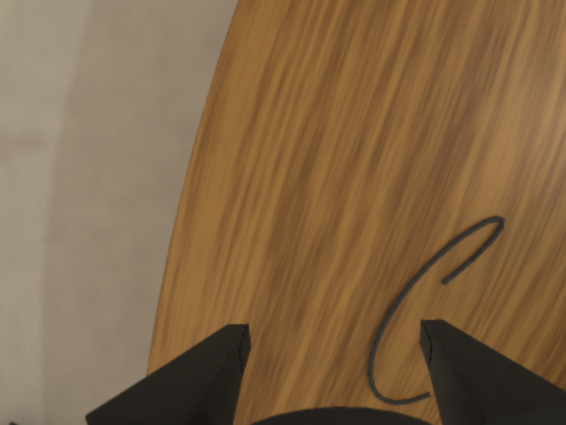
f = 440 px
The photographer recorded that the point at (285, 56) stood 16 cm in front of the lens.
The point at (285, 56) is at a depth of 16 cm.
